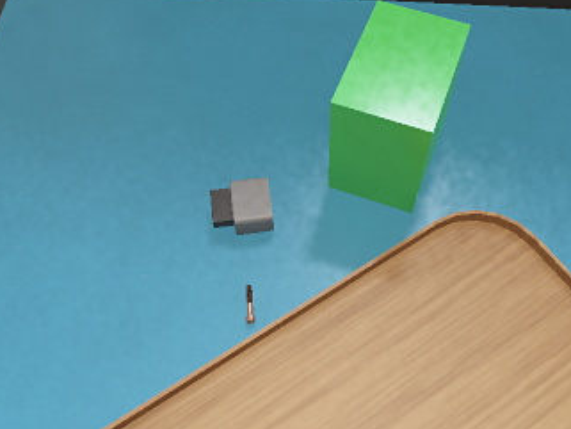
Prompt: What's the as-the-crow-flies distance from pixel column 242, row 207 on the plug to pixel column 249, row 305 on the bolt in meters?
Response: 0.051

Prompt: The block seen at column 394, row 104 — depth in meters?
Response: 0.296

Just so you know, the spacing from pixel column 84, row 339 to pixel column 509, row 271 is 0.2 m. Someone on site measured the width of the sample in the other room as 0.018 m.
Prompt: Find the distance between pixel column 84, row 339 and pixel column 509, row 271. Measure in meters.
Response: 0.2

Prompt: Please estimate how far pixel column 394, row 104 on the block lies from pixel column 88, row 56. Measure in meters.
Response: 0.2

